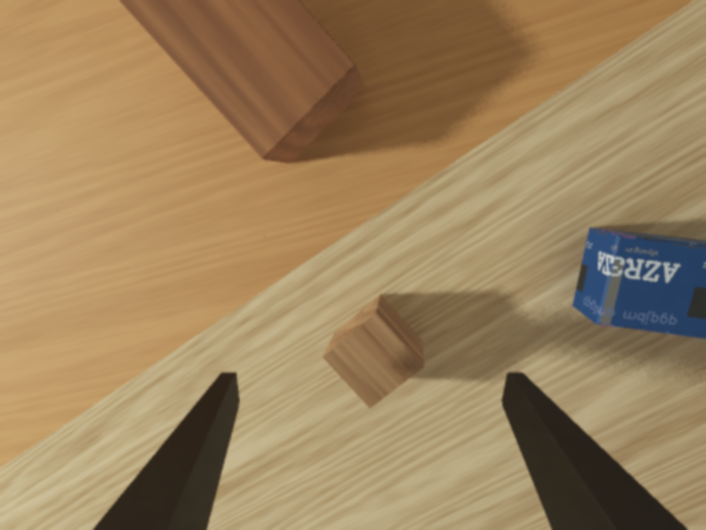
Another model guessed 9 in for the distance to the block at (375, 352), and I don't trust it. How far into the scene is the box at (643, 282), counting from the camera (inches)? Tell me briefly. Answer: About 6 in.
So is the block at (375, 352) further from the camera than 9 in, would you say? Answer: No.
